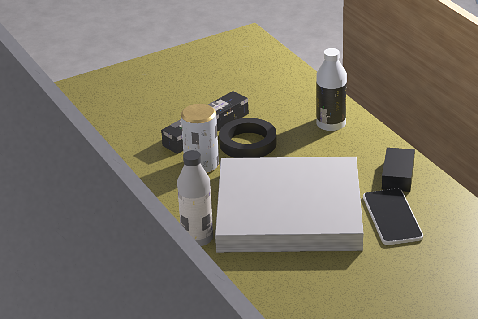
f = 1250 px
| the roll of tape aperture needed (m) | 0.11 |
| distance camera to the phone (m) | 2.24 |
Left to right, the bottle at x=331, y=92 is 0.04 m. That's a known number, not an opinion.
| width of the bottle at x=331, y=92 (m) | 0.04 |
